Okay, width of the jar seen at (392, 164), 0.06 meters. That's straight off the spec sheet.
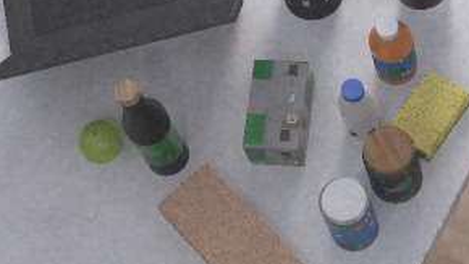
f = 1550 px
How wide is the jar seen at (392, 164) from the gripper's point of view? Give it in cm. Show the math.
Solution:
Actual size ≈ 6.0 cm (as stated)
No estimate is needed, so the answer is 6.0 cm.
